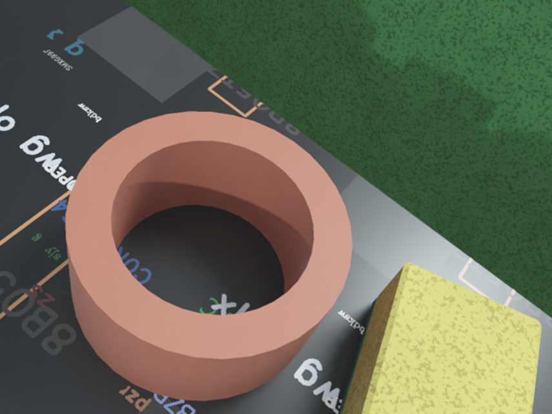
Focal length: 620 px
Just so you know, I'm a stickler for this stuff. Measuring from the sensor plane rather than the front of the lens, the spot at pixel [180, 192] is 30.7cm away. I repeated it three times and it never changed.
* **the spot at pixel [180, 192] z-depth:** 30.7cm.
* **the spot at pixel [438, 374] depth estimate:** 25cm.
